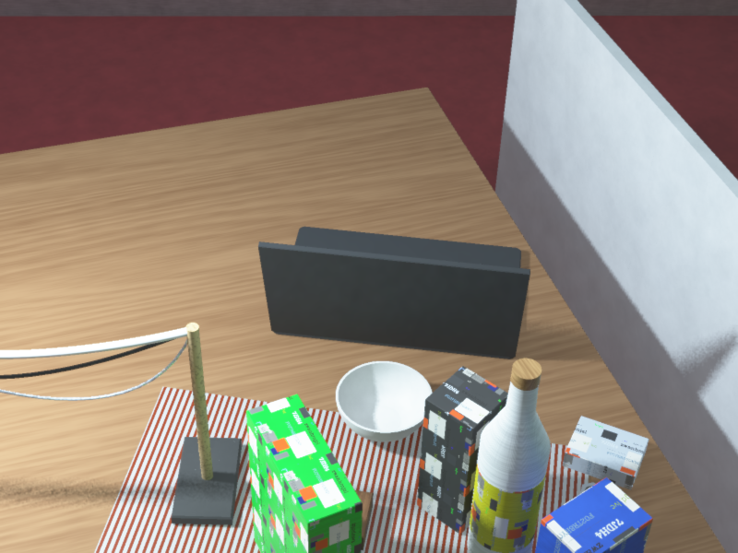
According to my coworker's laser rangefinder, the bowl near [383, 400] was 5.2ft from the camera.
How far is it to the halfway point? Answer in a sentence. That comes to 2.6ft.
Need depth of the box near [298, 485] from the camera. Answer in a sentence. It's 3.9ft away.
